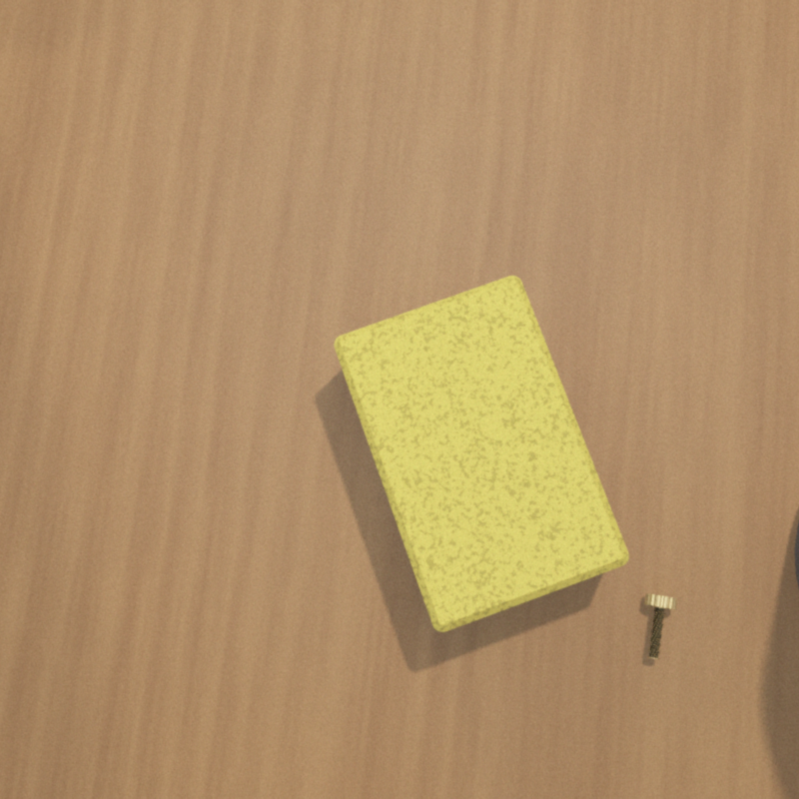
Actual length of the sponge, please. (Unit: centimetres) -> 8.9
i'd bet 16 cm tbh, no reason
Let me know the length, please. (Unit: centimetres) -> 8.9
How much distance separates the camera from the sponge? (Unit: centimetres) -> 29
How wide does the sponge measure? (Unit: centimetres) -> 5.8
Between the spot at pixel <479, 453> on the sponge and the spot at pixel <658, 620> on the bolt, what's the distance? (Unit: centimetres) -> 7.9
